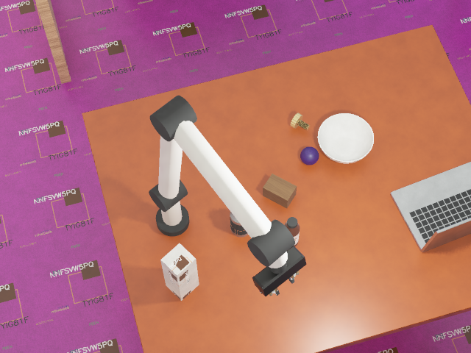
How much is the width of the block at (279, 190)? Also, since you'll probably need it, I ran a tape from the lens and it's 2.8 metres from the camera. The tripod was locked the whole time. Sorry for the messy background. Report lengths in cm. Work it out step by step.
Distance = 280.0 cm (as stated)
Edges: (266, 183), (293, 198)
Apparent size = √((293 − 266)² + (198 − 183)²) = 31 px
Focal length ≈ 960 px
True size = distance × apparent size ÷ focal length = 280.0 × 31 ÷ 960 = 9.0 cm
